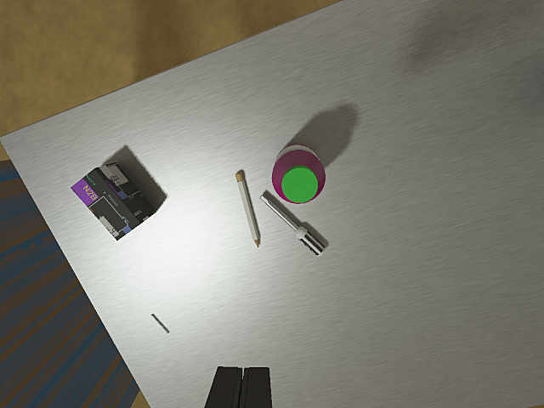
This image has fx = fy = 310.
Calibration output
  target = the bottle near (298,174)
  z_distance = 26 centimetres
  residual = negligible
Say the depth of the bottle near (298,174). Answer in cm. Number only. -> 26
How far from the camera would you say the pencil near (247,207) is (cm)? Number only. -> 37.2
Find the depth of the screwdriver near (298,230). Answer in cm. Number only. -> 37.1
